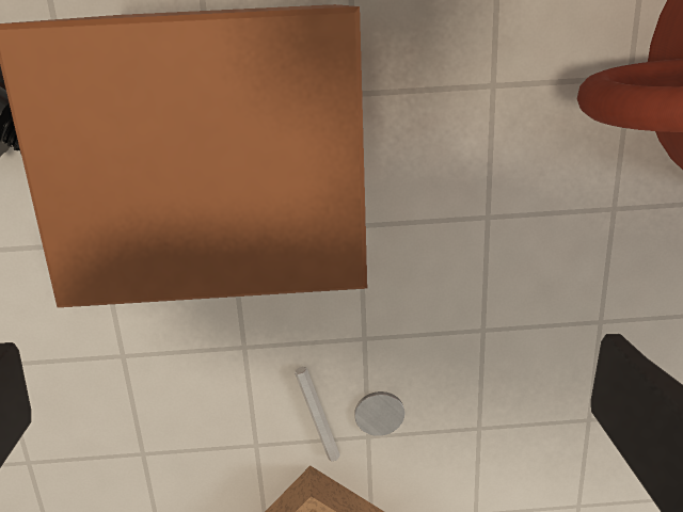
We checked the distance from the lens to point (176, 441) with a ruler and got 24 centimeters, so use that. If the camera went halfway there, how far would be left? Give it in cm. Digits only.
12

